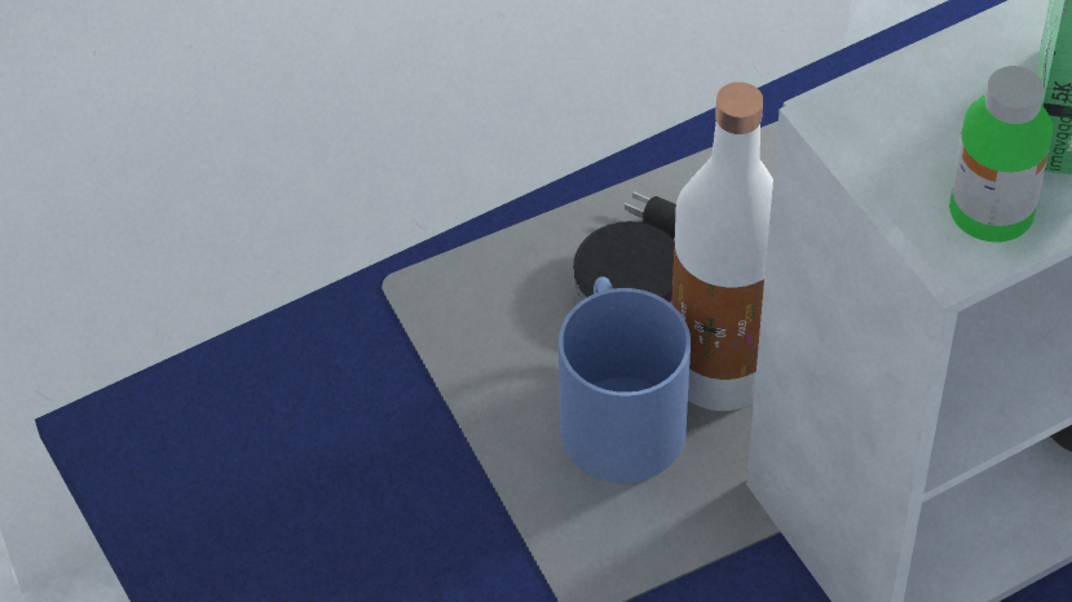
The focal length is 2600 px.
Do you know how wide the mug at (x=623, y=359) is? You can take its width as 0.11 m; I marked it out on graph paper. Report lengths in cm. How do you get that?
Physical span = 11.0 cm (your figure)
There's nothing to calculate: the width is 11.0 cm.
